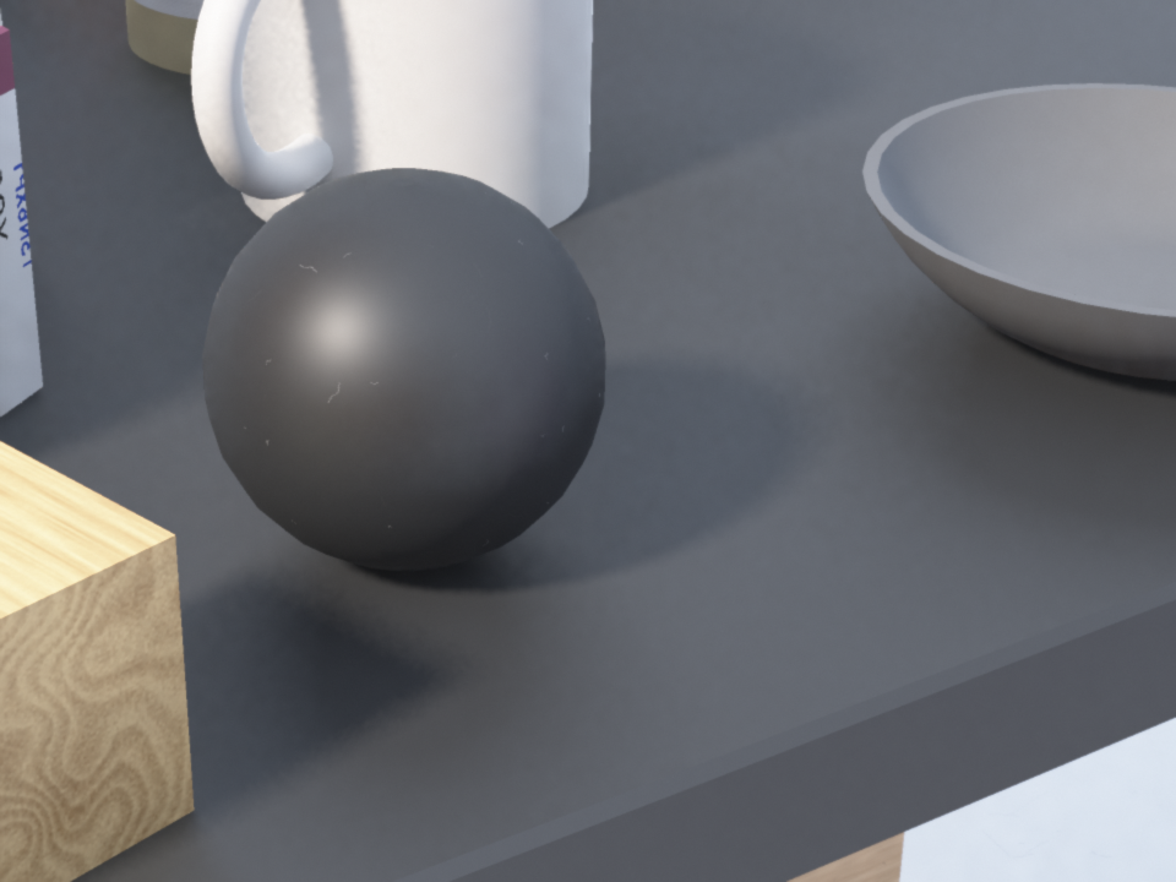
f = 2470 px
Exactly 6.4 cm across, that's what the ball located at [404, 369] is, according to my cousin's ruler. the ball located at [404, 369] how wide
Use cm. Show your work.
Actual span ≈ 6.4 cm (given)
There's nothing to calculate: the width is 6.4 cm.
